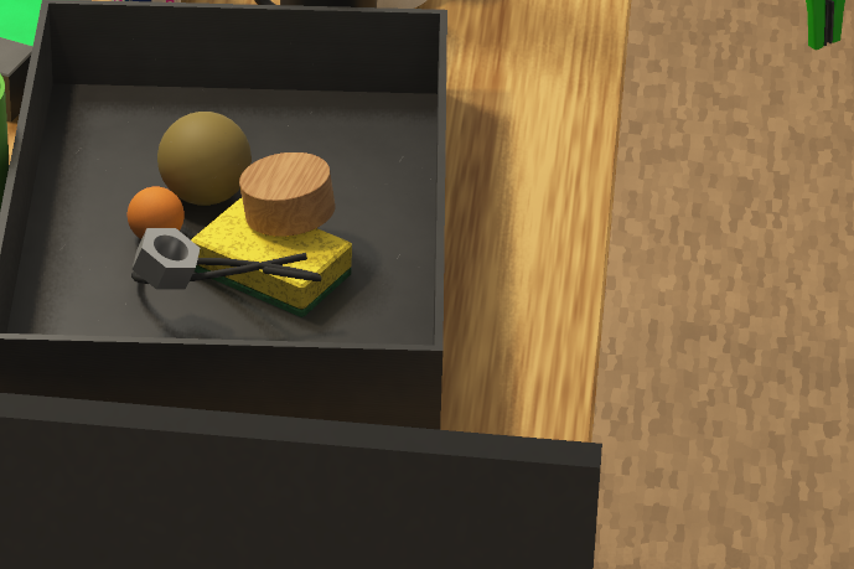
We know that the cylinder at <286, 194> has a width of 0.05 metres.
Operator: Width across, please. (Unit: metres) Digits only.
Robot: 0.05
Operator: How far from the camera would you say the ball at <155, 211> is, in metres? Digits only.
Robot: 1.88
